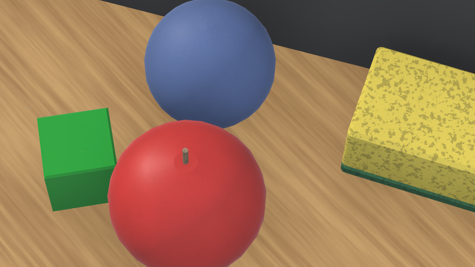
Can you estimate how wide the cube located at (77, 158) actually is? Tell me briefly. The cube located at (77, 158) has a width of 3.5 cm.
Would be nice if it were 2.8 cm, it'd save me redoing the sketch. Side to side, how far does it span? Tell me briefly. Measured across, the cube located at (77, 158) comes to 3.5 cm.
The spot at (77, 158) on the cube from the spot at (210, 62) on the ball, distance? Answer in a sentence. The segment joining the spot at (77, 158) on the cube and the spot at (210, 62) on the ball has a length of 7.8 cm.
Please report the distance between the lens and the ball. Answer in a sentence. Relative to the camera, the ball sits at a depth of 53.9 cm.
